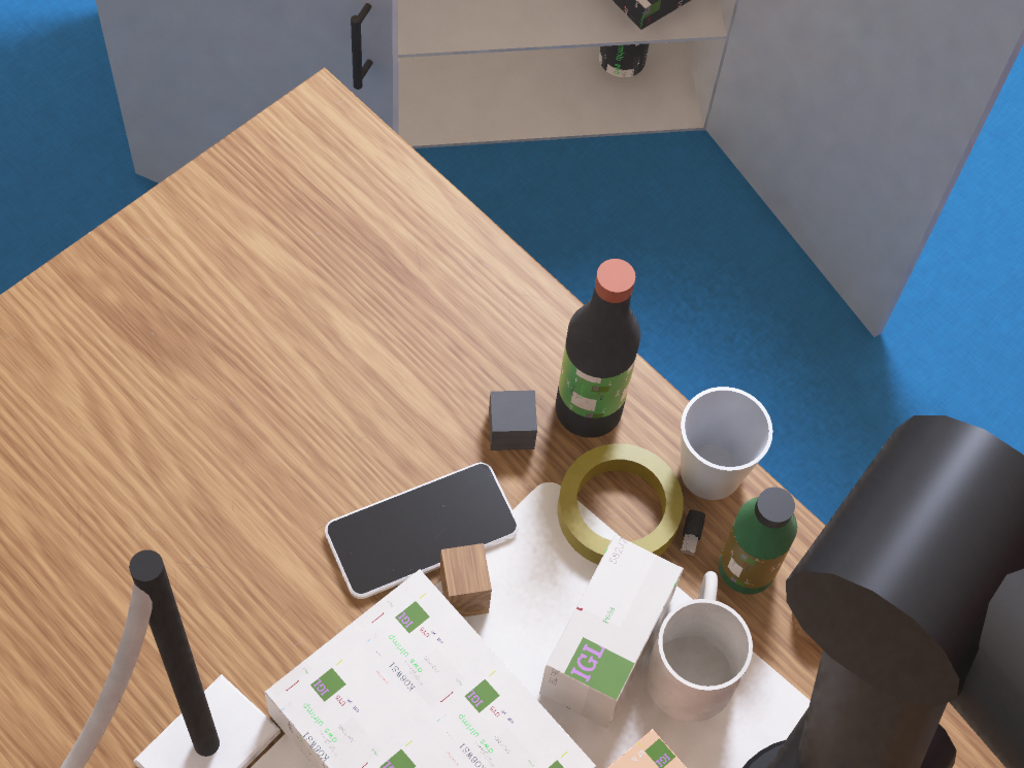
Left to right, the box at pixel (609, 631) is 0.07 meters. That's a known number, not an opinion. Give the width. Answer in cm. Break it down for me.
Real span ~ 7.0 cm, as given
Answer: 7.0 cm
